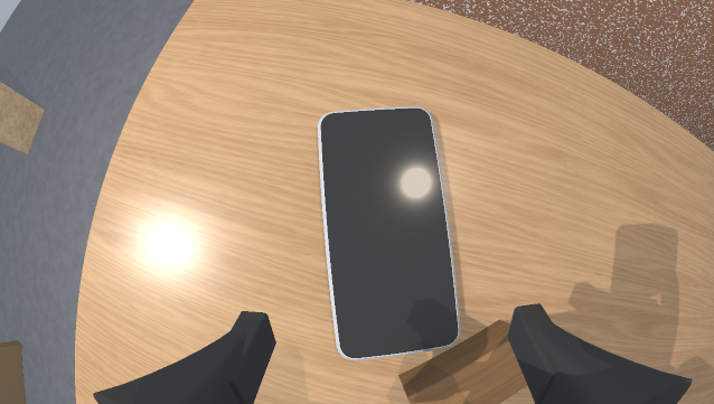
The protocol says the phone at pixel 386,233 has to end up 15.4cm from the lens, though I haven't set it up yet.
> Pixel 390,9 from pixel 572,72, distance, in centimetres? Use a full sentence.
Going straight from pixel 390,9 to pixel 572,72 covers 15.9cm.
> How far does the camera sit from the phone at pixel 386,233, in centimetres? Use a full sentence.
The camera is separated from the phone at pixel 386,233 by 17.1cm.
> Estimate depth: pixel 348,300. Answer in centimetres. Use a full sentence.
The range from the camera to pixel 348,300 is 16.4cm.
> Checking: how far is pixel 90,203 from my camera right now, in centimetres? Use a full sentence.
Measured from the camera, pixel 90,203 is 114.1cm away.
